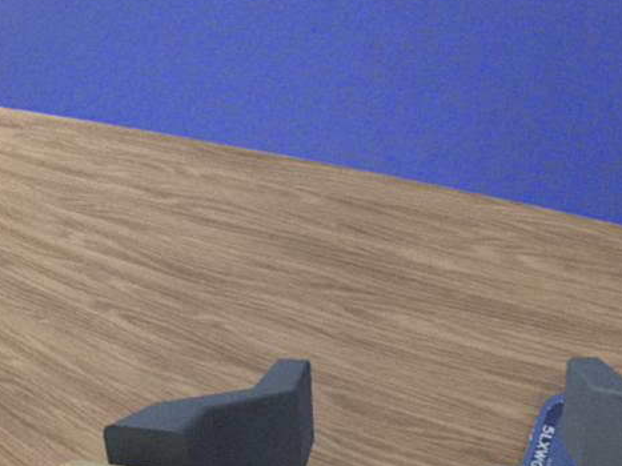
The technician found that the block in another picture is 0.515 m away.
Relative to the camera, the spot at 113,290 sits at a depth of 0.483 m.
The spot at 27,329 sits 0.492 m from the camera.
